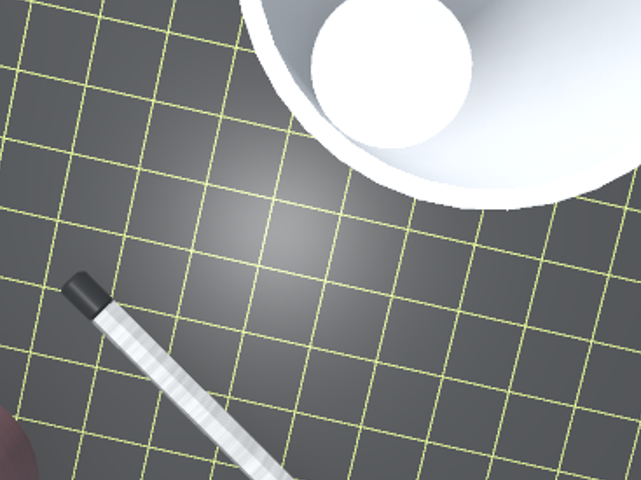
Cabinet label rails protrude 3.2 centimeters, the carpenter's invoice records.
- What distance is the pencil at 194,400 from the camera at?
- Approximately 18.4 centimeters.
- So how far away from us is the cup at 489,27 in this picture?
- Approximately 16.9 centimeters.
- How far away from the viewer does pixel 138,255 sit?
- Approximately 18.9 centimeters.
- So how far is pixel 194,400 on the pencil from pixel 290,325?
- Approximately 3.6 centimeters.
